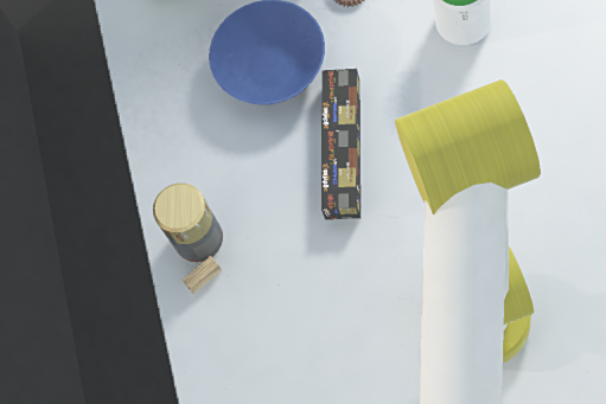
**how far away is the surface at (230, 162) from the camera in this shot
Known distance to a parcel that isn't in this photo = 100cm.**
184.4cm.

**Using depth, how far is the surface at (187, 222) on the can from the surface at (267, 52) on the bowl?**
32.3cm.

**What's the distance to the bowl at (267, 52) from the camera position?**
189.2cm.

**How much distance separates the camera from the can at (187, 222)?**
168.8cm.

